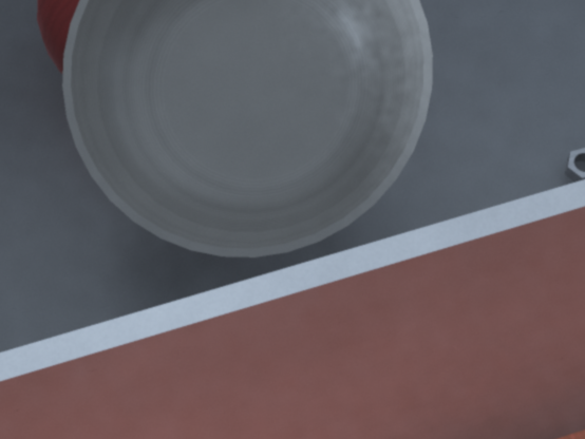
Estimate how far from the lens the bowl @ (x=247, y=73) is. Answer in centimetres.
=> 44.5cm
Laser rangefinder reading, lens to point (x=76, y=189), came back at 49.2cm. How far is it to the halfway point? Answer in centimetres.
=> 24.6cm
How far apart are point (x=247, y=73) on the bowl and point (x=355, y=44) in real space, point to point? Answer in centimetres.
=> 4.1cm
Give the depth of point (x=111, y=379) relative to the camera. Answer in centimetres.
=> 24.8cm
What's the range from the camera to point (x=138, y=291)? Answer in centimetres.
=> 47.2cm
